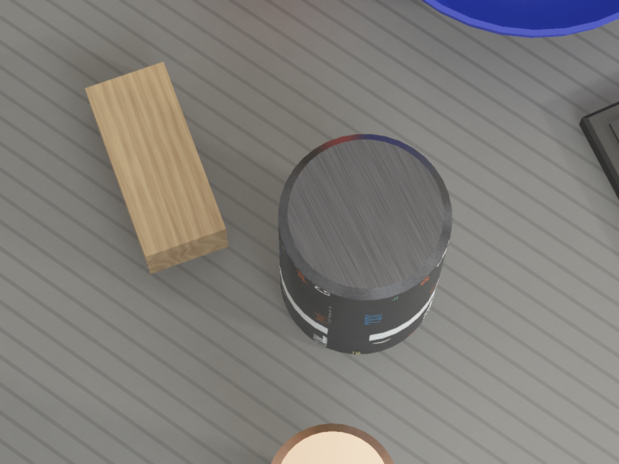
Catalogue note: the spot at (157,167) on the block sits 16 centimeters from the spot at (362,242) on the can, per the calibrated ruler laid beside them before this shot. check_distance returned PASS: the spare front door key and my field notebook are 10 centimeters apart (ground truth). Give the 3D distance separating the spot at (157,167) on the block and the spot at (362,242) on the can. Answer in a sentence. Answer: I get 16 centimeters.
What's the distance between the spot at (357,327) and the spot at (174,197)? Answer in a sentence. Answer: It comes to 13.2 centimeters.
